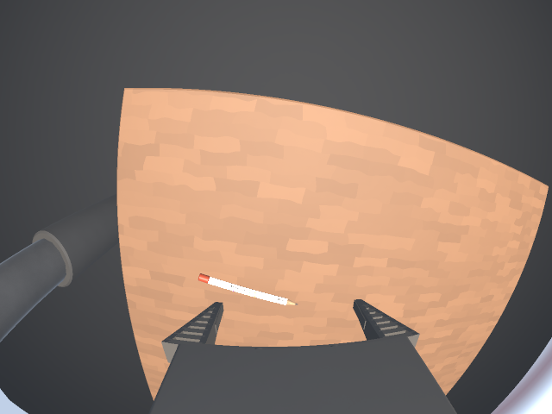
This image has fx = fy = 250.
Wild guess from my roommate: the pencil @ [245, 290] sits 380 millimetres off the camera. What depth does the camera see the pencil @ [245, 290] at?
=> 285 millimetres
